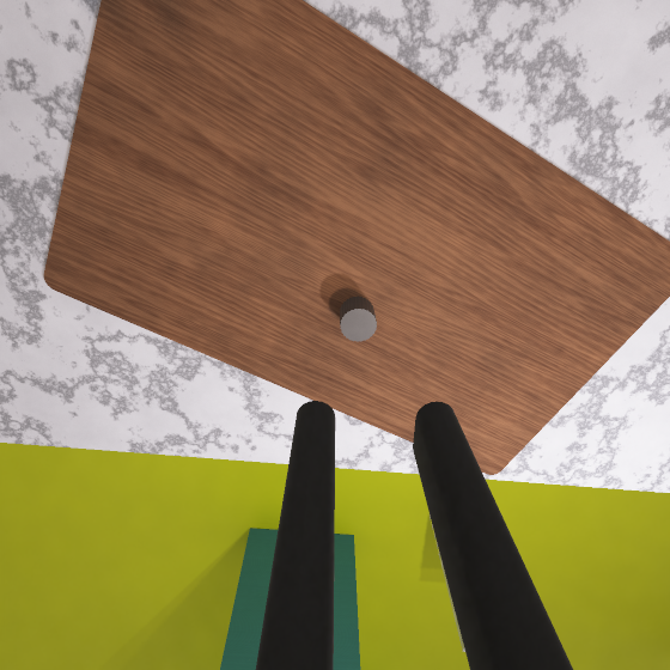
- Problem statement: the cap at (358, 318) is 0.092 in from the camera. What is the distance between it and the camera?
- That 0.092 in doesn't fit this picture. I'd estimate 15.2 in.
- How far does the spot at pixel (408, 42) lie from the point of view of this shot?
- 12.4 in
